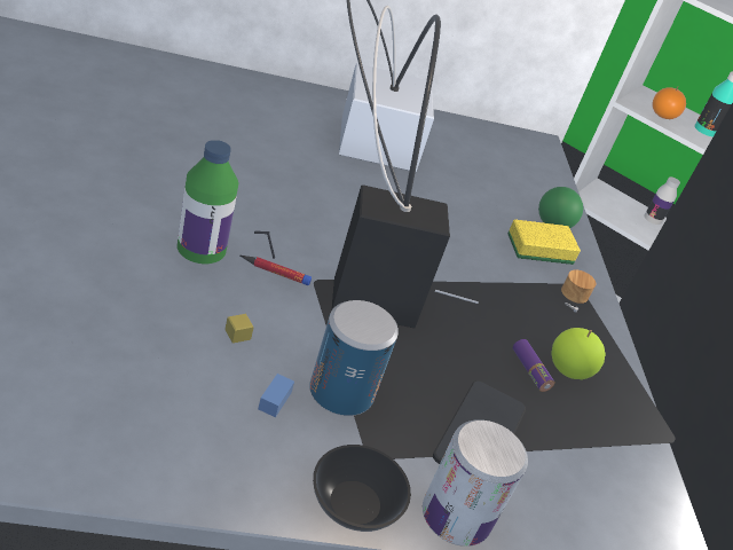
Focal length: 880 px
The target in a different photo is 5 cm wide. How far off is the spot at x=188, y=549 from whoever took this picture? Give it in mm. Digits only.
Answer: 1846
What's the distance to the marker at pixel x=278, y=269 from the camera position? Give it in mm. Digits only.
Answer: 1104
